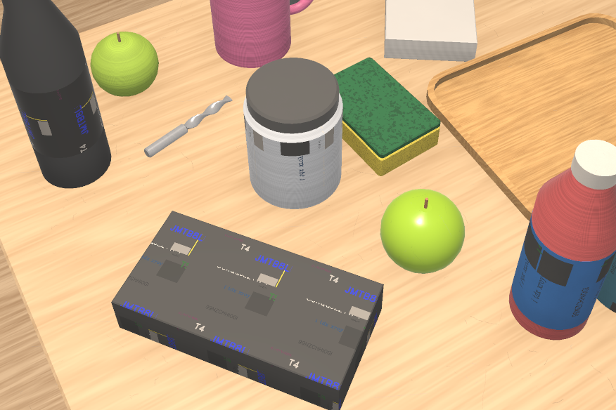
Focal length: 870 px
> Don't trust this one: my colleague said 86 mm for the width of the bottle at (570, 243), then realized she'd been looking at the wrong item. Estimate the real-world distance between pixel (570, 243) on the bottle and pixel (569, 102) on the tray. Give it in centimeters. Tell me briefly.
Just about 27.4 cm.
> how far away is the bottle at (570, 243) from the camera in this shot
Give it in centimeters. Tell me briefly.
Close to 55.7 cm.
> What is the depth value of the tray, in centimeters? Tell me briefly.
I'd estimate 80.7 cm.
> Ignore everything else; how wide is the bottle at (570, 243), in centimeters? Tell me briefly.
Roughly 5.8 cm.
